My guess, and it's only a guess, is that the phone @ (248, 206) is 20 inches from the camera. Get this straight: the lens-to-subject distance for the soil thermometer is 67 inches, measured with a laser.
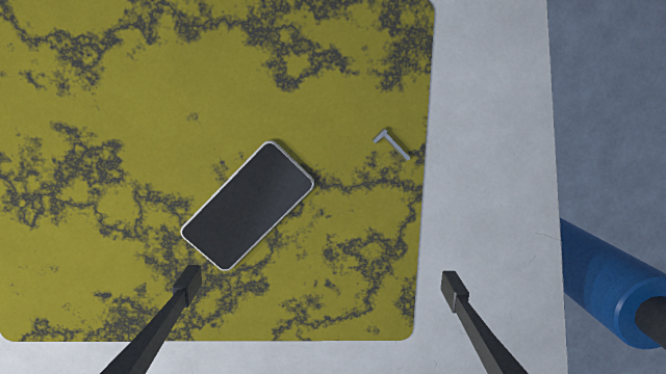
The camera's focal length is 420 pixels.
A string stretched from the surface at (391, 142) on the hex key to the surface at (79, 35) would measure 12.5 inches.
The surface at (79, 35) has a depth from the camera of 15.5 inches.
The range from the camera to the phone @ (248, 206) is 16.9 inches.
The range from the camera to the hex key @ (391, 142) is 16.6 inches.
